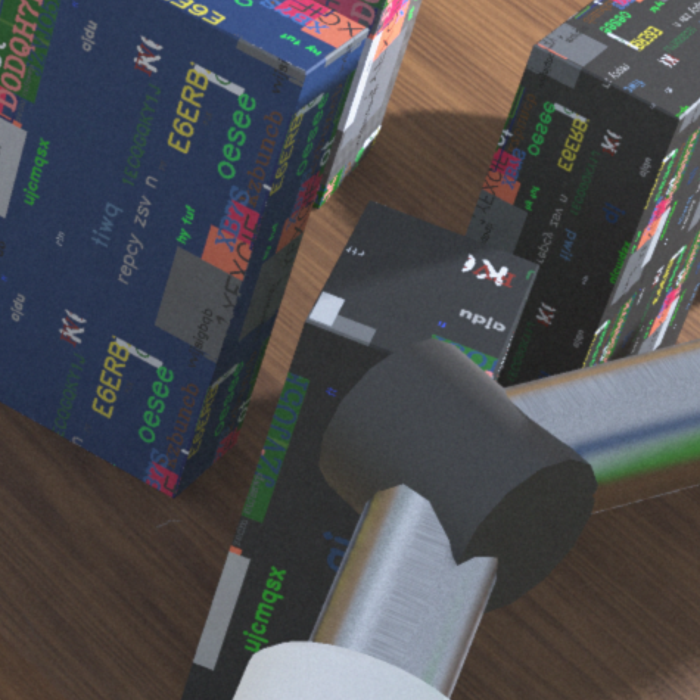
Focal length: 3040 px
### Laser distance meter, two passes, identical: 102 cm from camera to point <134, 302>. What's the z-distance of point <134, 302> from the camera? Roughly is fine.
102 cm.

